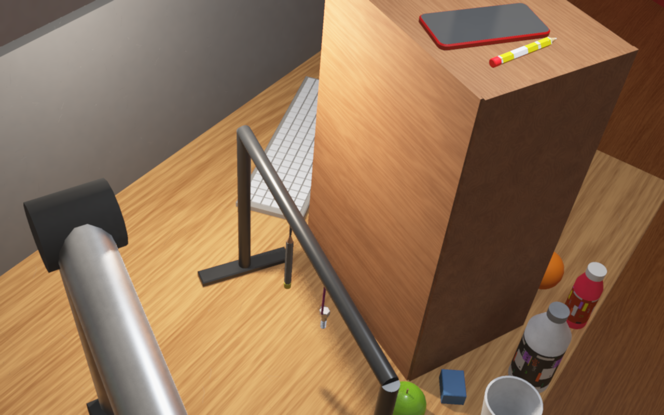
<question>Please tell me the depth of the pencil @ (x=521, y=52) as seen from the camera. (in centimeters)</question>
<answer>approximately 87 cm</answer>
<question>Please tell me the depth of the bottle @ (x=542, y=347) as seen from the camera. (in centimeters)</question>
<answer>approximately 111.6 cm</answer>
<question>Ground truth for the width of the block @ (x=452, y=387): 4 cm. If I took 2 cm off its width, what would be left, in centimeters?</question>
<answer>2 cm</answer>
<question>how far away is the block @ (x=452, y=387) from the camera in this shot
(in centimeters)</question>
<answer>approximately 116.9 cm</answer>
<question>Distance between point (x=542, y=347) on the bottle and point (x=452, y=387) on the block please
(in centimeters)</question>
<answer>approximately 15 cm</answer>
